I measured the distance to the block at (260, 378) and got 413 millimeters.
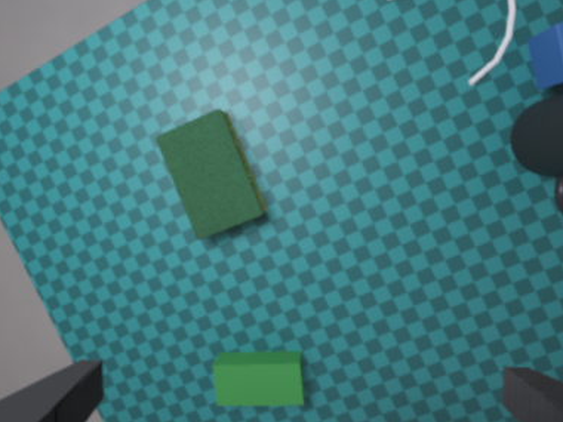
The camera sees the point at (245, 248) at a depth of 426 millimeters.
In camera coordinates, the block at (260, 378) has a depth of 413 millimeters.
